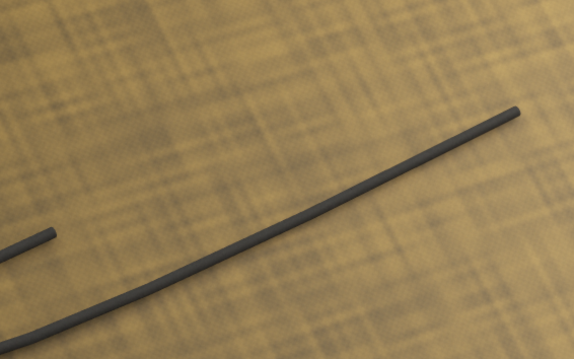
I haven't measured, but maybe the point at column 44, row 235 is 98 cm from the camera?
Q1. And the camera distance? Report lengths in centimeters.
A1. 87.1 cm

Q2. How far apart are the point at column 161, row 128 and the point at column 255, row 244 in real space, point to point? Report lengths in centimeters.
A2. 4.3 cm

